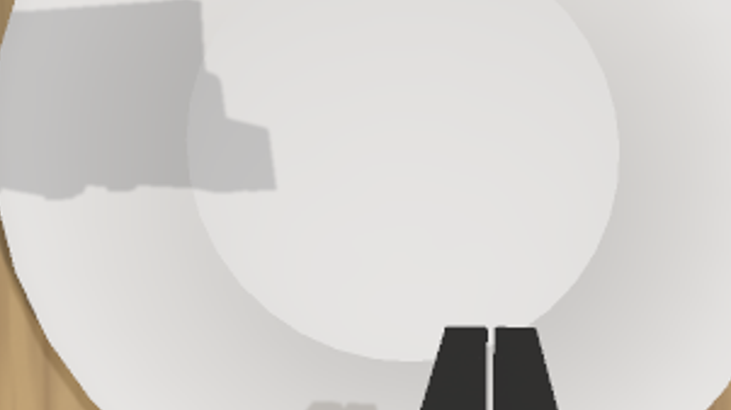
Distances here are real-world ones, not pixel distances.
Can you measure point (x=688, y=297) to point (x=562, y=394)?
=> 2.9 cm
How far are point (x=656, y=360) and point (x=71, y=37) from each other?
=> 11.6 cm
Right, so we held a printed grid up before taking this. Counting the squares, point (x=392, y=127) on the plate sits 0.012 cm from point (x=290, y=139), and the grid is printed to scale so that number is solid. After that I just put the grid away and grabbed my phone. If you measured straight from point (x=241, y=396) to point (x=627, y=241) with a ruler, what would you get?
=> 7.6 cm
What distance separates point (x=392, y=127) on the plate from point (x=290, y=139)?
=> That 0.012 cm doesn't fit this picture. I'd estimate 1.9 cm.
